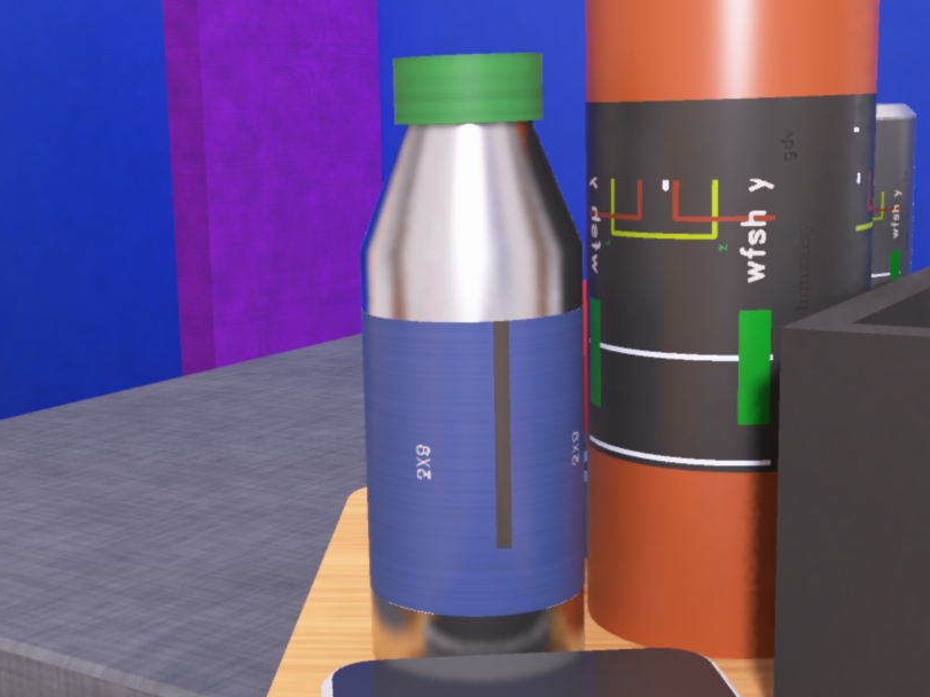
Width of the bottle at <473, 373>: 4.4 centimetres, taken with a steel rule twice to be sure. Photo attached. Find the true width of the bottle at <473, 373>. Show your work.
Actual size = 4.4 cm (given)
So the width is 4.4 cm.
